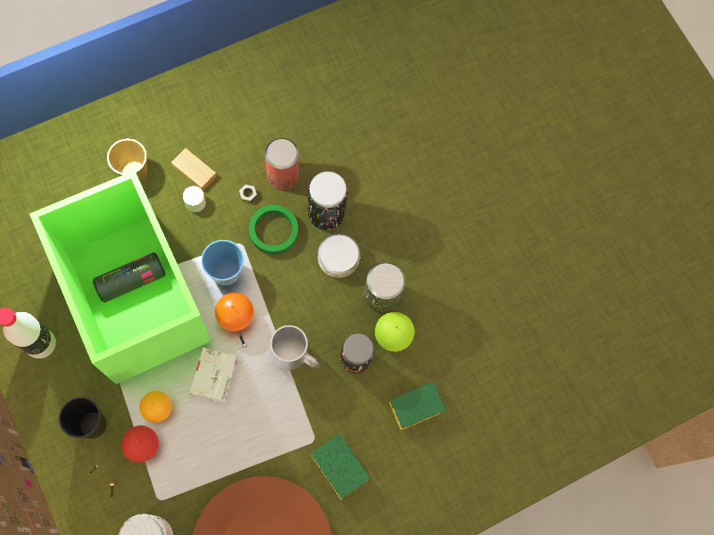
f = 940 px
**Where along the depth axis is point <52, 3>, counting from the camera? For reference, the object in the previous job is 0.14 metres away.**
Maybe 3.08 metres.

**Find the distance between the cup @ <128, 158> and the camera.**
Around 1.93 metres.

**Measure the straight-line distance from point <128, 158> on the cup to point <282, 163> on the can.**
Estimated: 0.34 metres.

